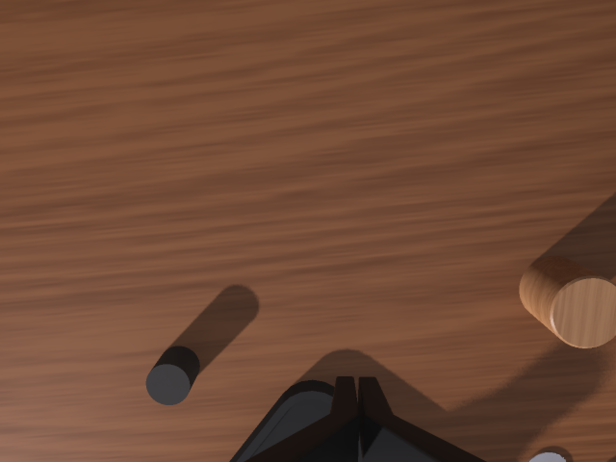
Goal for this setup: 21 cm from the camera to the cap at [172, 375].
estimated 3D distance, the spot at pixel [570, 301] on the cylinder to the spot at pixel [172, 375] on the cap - 18.3 cm.
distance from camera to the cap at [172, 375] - 25.8 cm.
